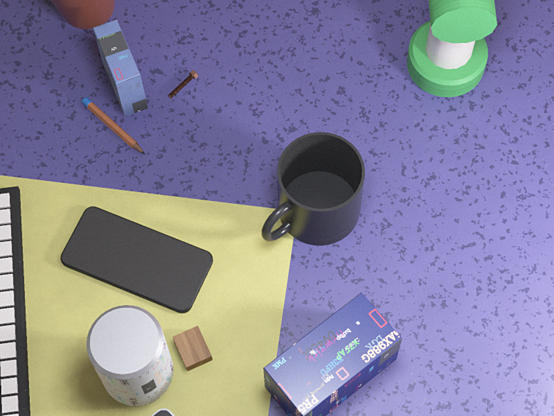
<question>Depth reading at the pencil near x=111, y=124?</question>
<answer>~134.4 cm</answer>
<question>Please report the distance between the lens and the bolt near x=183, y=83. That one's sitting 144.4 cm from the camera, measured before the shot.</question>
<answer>144.4 cm</answer>
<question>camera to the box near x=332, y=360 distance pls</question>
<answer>~122.9 cm</answer>
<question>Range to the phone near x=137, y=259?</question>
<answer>~135 cm</answer>
